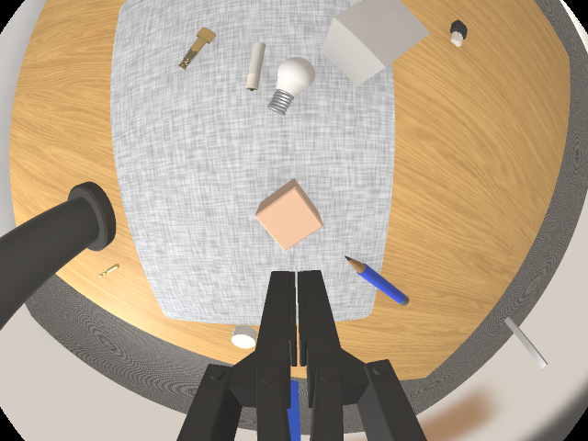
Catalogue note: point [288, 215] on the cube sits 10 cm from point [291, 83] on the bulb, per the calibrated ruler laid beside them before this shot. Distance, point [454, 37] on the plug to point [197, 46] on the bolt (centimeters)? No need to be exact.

25

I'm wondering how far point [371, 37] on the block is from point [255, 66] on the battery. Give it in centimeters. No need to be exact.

9

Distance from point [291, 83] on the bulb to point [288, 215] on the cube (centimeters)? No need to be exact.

10

